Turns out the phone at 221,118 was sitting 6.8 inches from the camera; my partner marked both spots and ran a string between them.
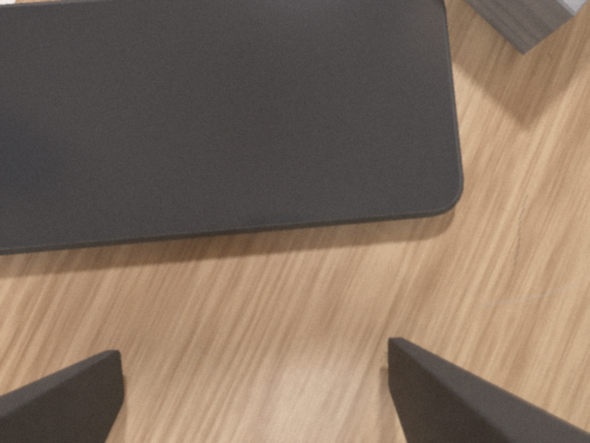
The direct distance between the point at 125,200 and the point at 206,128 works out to 1.6 inches.
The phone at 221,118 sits 6.8 inches from the camera.
